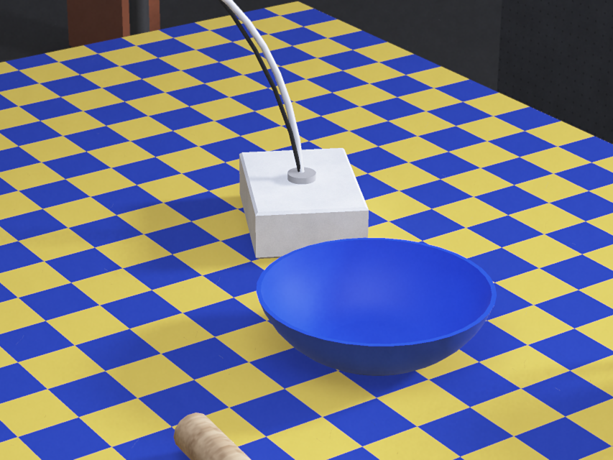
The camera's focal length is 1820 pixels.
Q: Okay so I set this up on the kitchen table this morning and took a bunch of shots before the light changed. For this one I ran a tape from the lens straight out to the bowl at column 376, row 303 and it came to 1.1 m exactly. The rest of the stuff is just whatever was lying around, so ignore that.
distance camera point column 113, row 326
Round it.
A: 1.1 m.
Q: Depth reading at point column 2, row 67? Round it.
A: 1.5 m.
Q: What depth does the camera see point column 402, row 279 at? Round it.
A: 1.1 m.
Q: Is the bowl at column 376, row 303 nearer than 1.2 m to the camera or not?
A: Yep.
